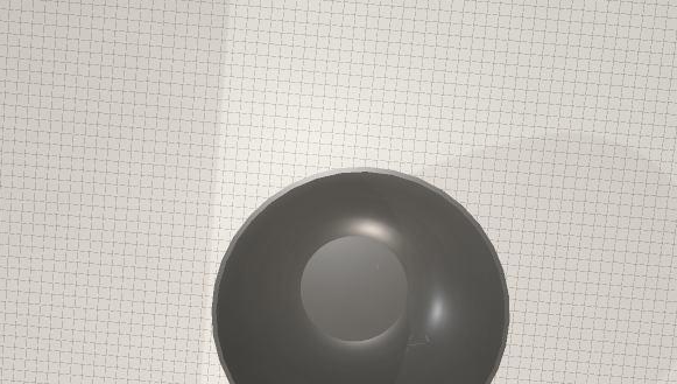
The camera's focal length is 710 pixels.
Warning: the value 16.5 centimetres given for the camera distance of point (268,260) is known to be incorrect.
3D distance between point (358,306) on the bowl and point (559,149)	17.9 centimetres
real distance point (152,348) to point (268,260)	11 centimetres
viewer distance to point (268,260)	48.8 centimetres
